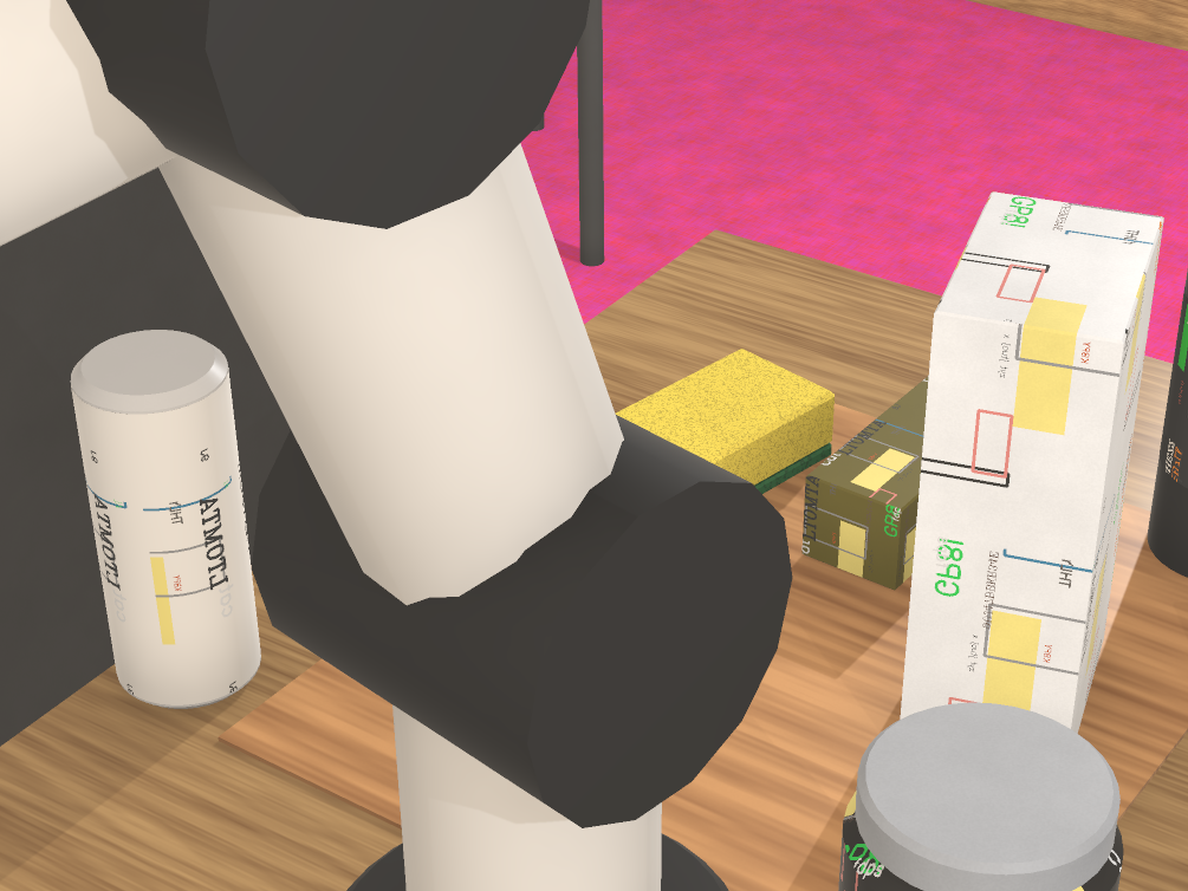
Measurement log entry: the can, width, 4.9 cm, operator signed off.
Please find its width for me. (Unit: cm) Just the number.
4.9
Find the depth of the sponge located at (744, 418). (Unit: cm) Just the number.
91.1
